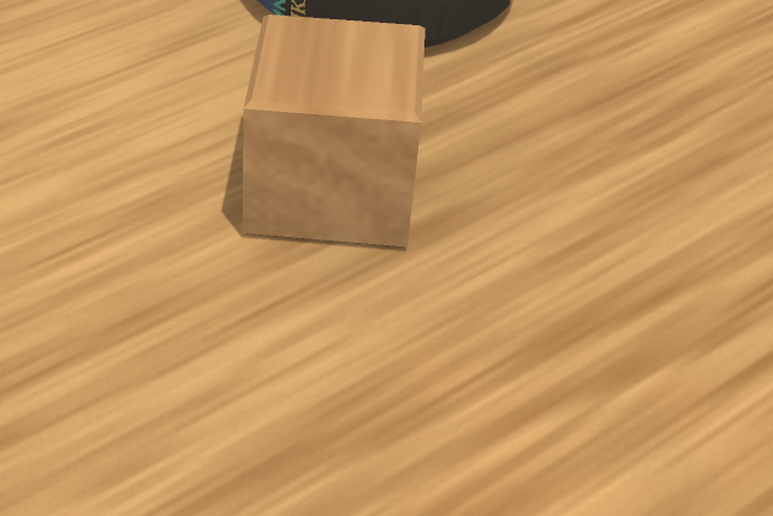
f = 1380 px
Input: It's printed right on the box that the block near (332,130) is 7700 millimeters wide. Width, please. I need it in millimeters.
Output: Roughly 33 millimeters. The 7700 millimeters figure must have the wrong number or unit.
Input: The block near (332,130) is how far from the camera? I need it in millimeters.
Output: Close to 261 millimeters.
